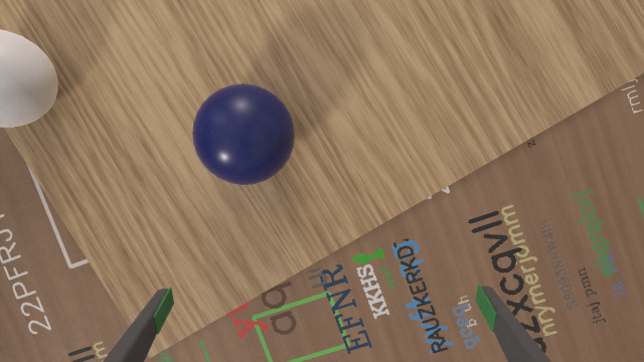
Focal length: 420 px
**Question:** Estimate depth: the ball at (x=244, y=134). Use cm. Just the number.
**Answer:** 21.2

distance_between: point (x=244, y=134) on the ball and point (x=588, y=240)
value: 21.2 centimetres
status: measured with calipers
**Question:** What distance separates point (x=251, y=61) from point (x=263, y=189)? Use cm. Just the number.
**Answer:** 8

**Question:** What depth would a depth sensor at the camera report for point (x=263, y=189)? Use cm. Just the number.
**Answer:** 27.1

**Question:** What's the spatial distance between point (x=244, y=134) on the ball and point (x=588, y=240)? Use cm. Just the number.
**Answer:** 21.2

